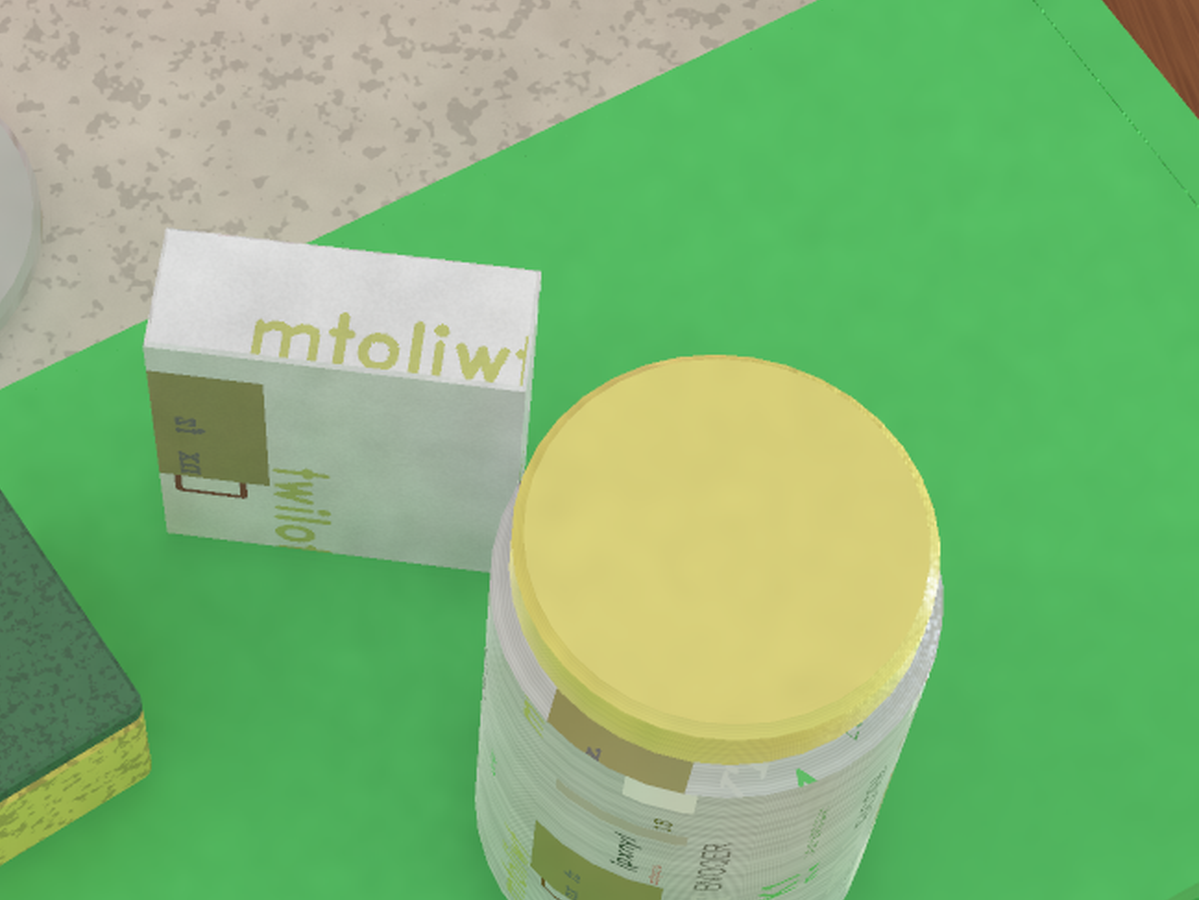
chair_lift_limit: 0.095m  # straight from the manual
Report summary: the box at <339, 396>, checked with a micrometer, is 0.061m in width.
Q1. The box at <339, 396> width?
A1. 0.061m.

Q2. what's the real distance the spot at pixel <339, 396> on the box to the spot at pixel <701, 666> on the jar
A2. 0.096m.

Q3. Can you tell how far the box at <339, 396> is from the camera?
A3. 0.522m.

